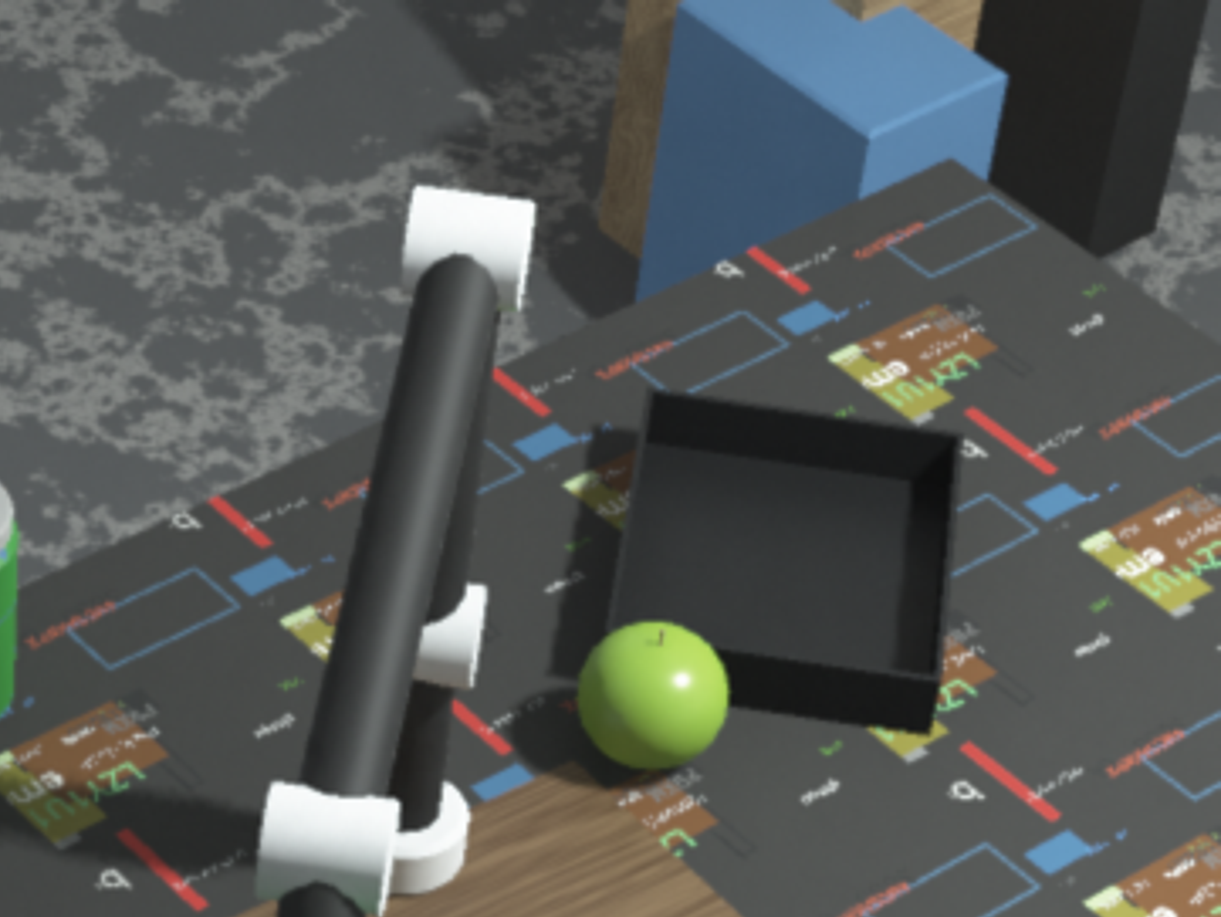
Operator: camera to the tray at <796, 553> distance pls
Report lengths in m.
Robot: It's about 2.8 m away.
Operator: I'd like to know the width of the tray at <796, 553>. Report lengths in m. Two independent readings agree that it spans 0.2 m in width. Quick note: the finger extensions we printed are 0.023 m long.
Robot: 0.2 m
